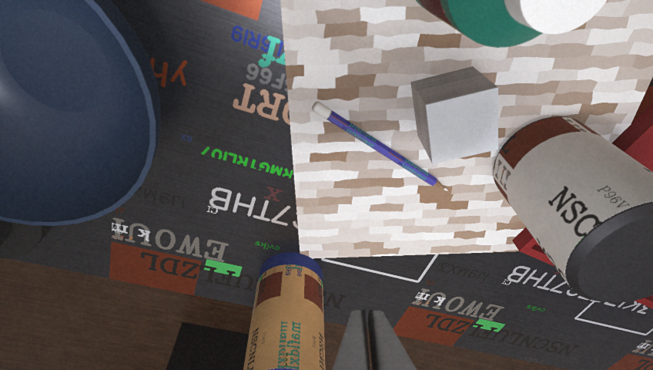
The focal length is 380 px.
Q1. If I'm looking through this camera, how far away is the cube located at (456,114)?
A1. I'd say 0.225 m.

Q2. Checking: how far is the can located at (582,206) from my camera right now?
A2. 0.204 m from the camera.

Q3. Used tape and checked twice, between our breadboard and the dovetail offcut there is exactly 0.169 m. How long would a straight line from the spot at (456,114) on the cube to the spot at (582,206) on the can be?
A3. Roughly 0.084 m.

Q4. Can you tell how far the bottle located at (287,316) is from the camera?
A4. Maybe 0.282 m.

